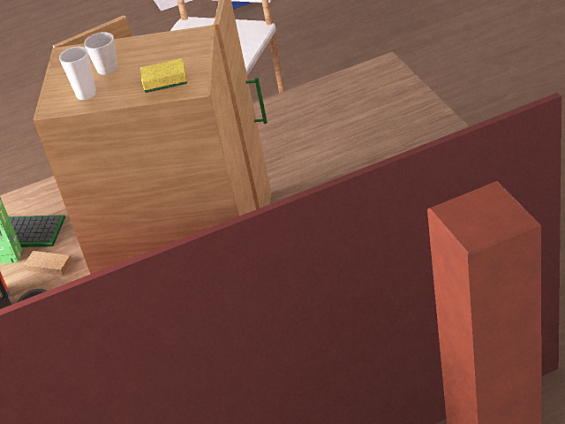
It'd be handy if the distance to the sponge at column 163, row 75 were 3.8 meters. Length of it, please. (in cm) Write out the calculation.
Depth ~ 247.5 cm
Opposite edges: (142, 80), (184, 70)
Span in the image = sqrt((184 - 142)**2 + (80 - 70)**2) = 43 px
Focal length ~ 1100 px
True span = depth * span in the image / focal length = 247.5 * 43 / 1100 = 9.7 cm
